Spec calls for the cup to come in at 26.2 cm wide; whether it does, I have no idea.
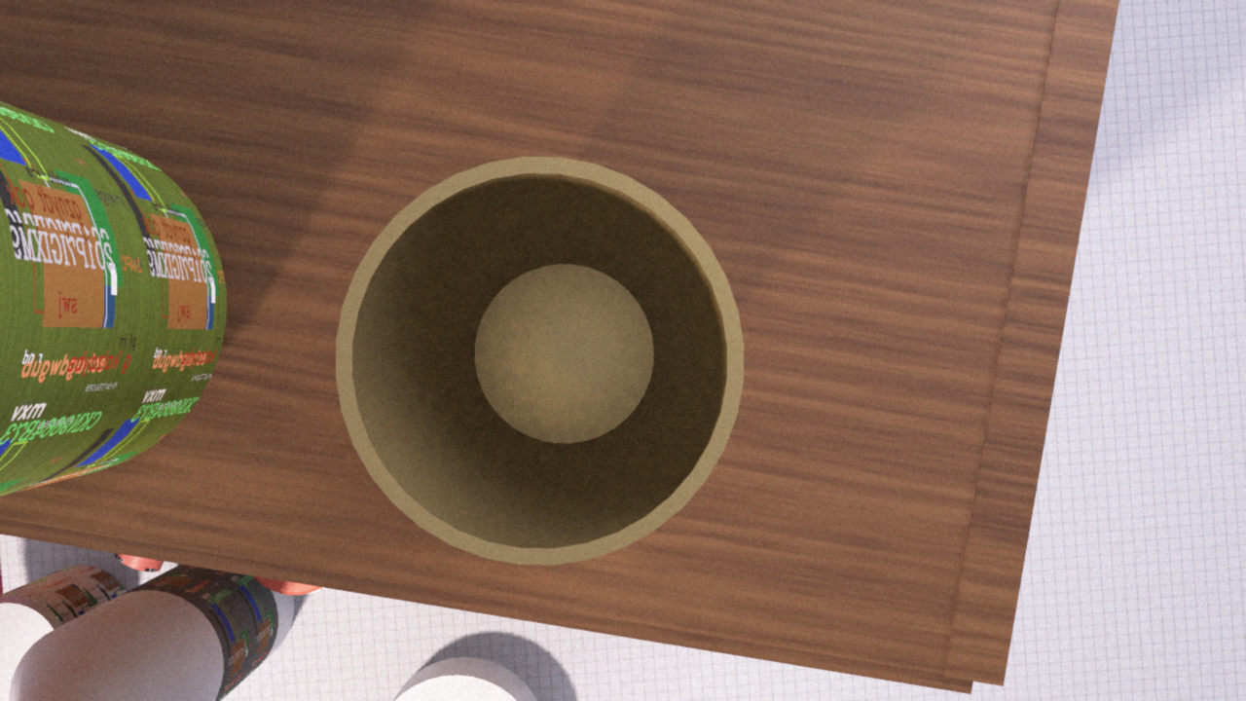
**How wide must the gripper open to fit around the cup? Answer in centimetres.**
7.3 cm

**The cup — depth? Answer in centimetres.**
31.4 cm

